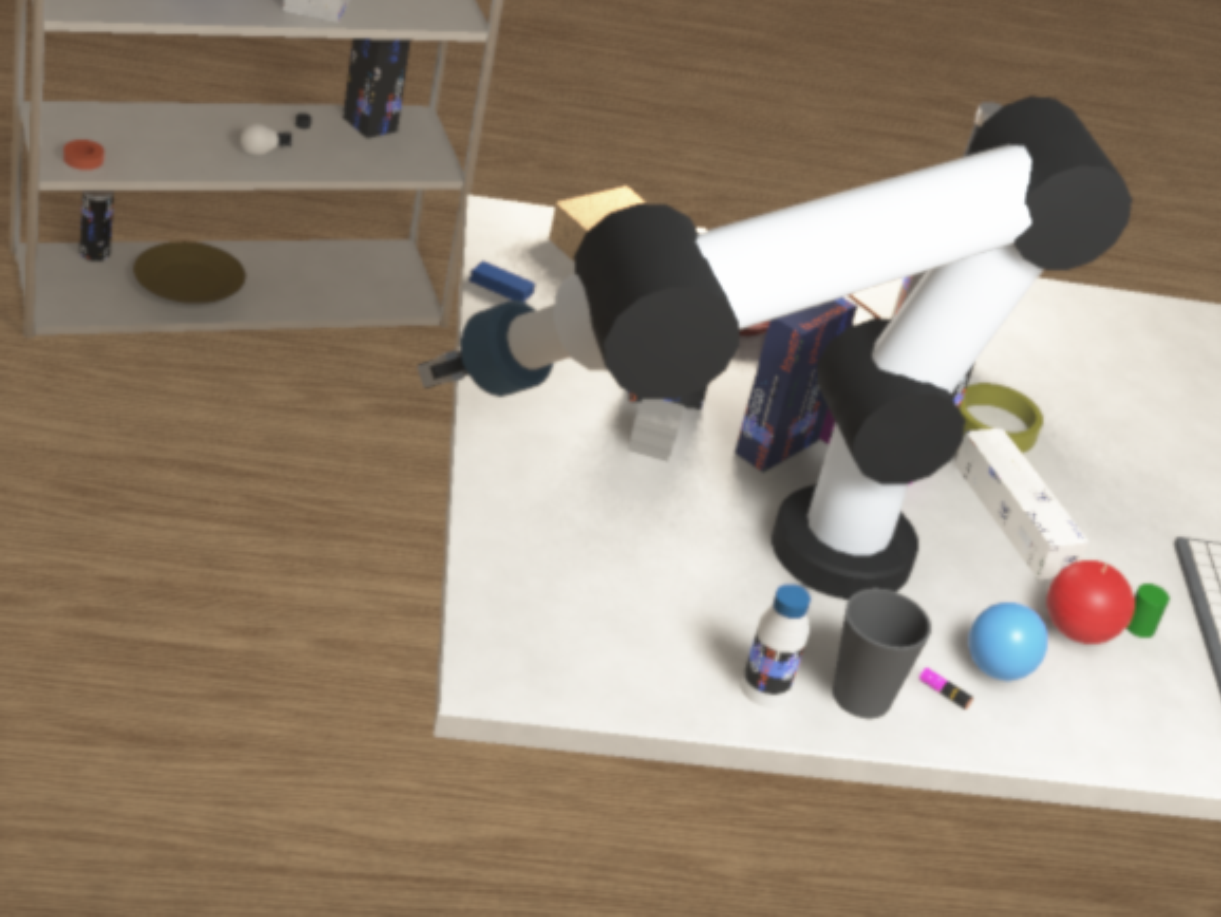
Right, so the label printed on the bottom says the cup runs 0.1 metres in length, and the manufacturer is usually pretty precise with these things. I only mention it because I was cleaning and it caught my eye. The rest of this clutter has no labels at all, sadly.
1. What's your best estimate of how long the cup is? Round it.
Based on your figure, 0.1 metres.
